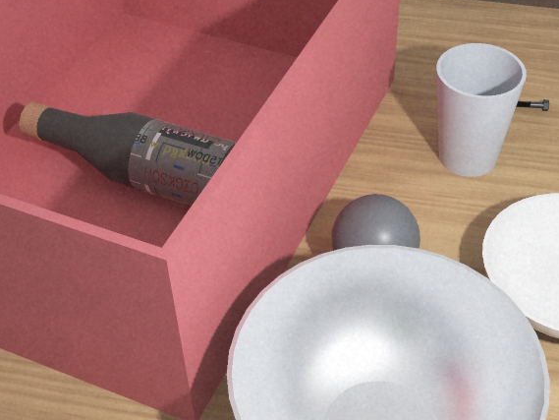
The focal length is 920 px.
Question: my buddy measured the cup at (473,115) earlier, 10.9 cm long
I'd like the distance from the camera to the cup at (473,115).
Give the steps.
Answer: True size ≈ 10.9 cm (from the question)
Endpoints: (448, 169), (490, 45)
Apparent size = √((490 - 448)² + (169 - 45)²) = 131 px
Distance from the camera = focal length · true size / apparent size = 920 · 10.9 / 131 = 76.5 cm
